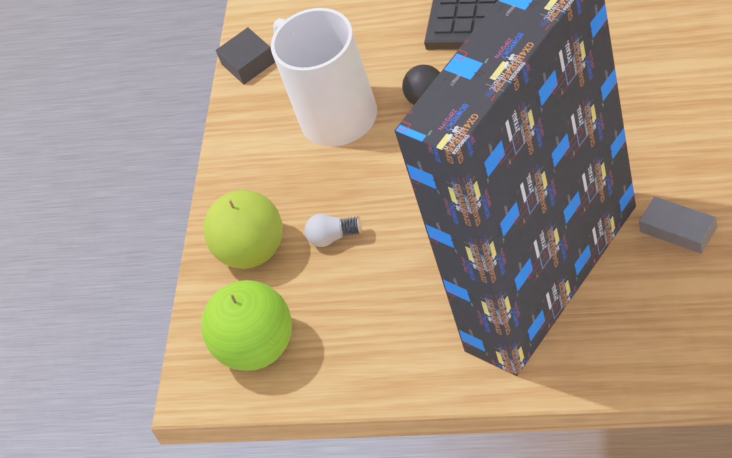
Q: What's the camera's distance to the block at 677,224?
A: 1.43 meters
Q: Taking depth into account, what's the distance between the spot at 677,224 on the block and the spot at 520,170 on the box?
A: 0.23 meters
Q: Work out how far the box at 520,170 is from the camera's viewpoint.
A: 1.26 meters
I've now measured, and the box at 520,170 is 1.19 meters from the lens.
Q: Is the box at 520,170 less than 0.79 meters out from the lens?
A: No
